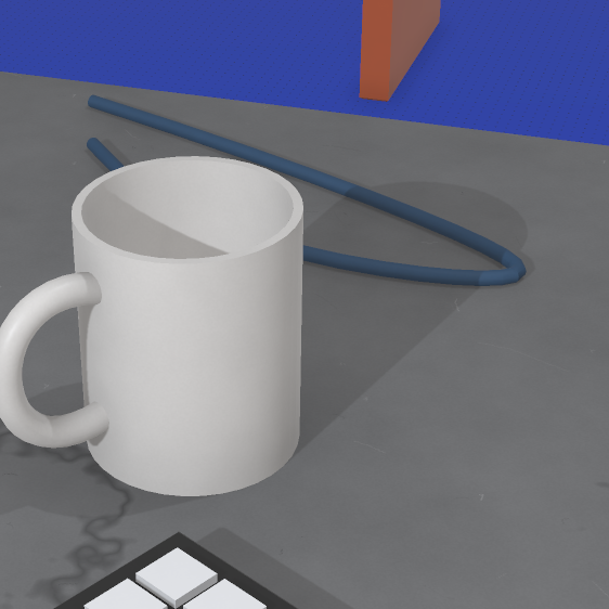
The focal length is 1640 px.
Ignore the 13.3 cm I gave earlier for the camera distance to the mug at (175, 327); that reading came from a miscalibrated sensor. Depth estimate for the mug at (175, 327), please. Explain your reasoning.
Actual span ≈ 9.3 cm
Edges: (3, 322), (300, 328)
Apparent span = √((300 − 3)² + (328 − 322)²) = 297 px
Distance = focal length × actual span / apparent span = 1640 × 9.3 / 297 = 51.4 cm
